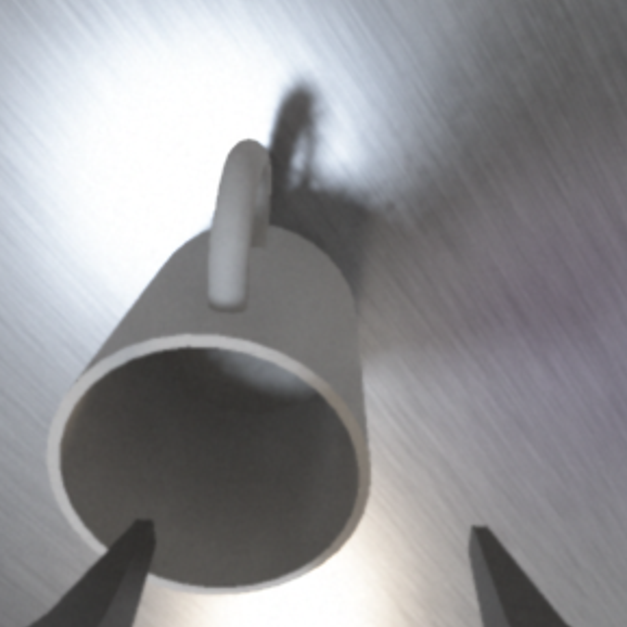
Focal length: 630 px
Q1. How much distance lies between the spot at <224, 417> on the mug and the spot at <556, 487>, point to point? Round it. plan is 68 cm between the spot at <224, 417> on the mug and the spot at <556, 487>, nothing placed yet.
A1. 15 cm.

